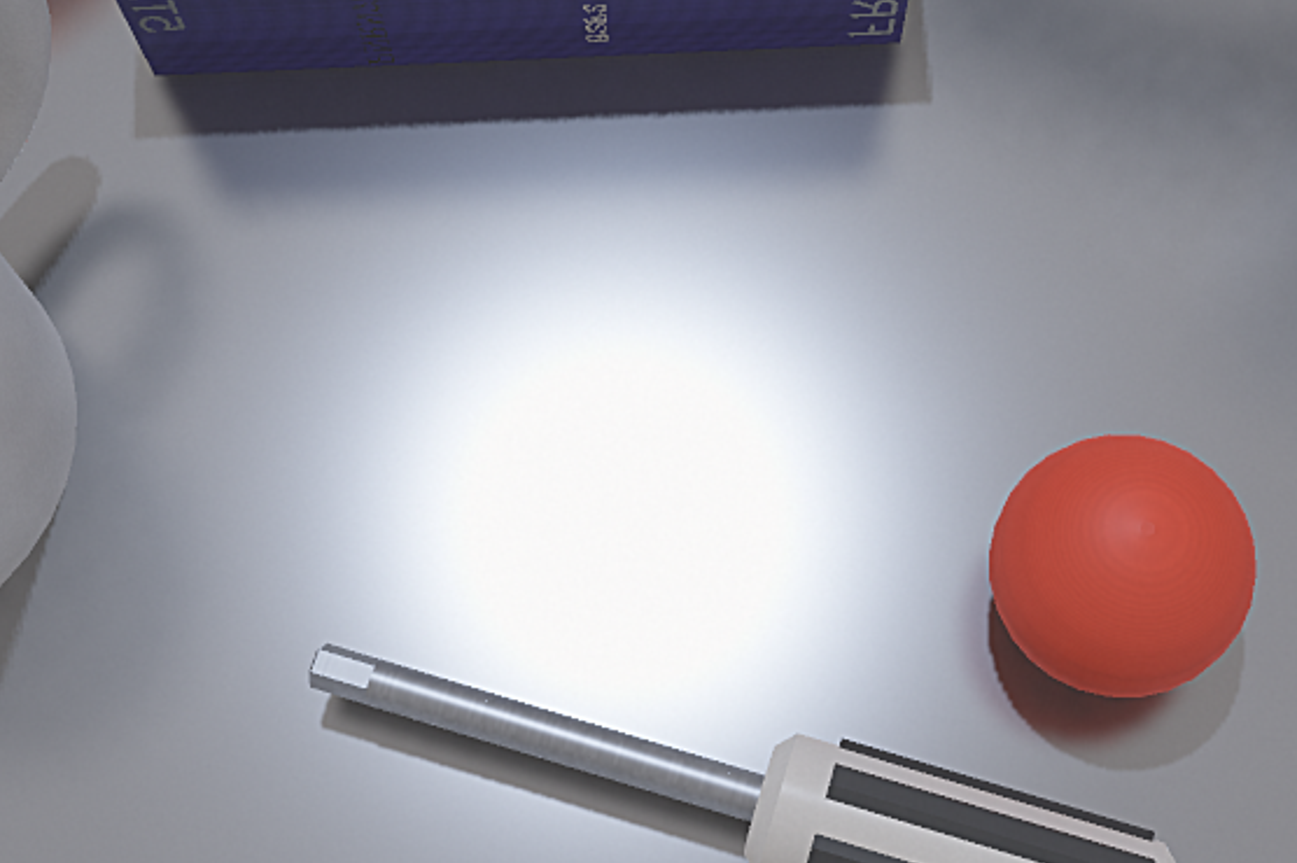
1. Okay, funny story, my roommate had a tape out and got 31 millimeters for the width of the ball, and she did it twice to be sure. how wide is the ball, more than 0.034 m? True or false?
False
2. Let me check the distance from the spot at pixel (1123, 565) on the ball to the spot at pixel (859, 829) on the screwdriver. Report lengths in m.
0.043 m
